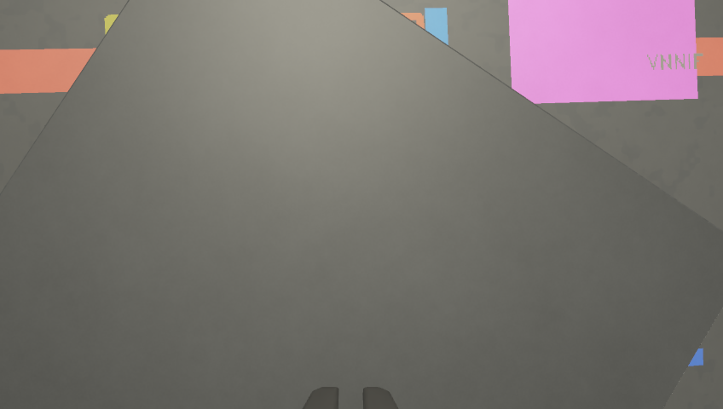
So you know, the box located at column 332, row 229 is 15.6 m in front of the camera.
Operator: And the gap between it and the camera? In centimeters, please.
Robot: Roughly 15.6cm. The 15.6 m figure must have the wrong number or unit.
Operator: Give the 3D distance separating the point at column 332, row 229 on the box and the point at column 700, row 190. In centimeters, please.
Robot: 17.1cm
